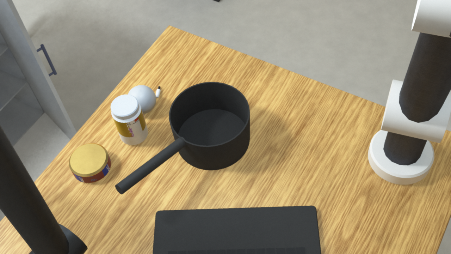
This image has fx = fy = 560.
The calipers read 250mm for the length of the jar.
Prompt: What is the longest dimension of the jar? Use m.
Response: 0.25

